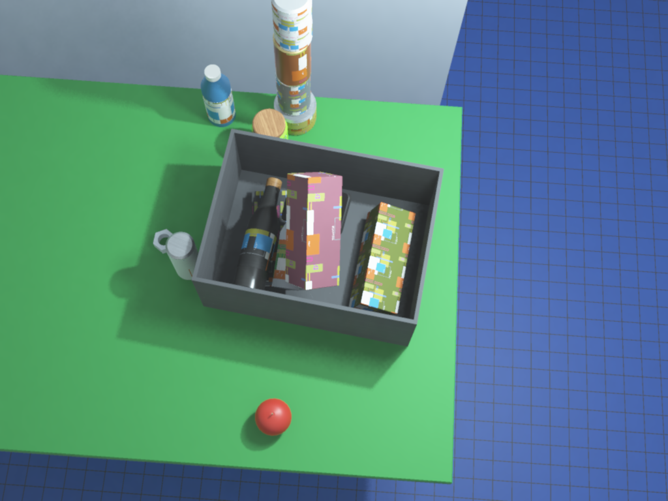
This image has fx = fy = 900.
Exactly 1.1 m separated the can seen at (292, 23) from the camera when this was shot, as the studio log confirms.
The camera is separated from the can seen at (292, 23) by 1.1 m.
